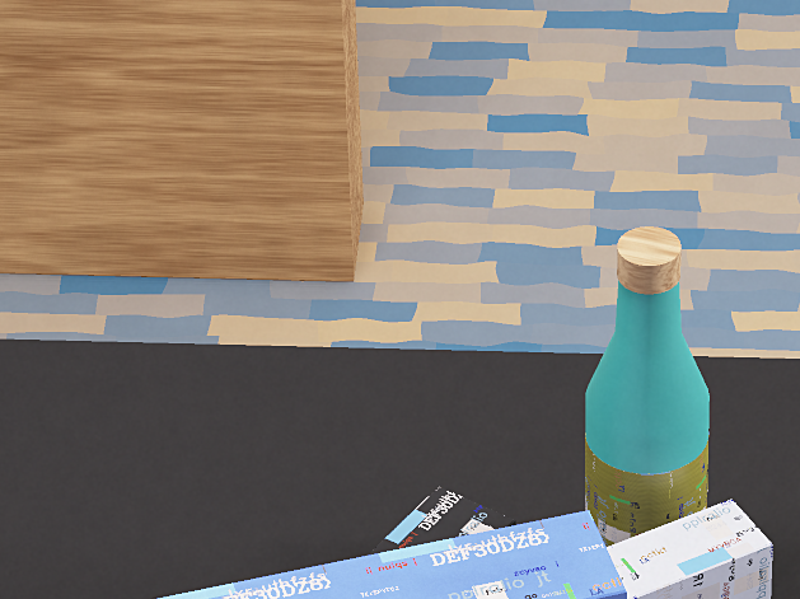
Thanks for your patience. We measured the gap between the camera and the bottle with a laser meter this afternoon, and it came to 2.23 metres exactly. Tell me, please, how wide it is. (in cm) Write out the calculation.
Distance = 223.0 cm (as stated)
Edge pixels: (588, 386), (706, 386)
Size in the image = 706 - 588 = 118 px
Focal length ≈ 4460 px
Real size = distance · size in the image / focal length = 223.0 · 118 / 4460 = 5.9 cm
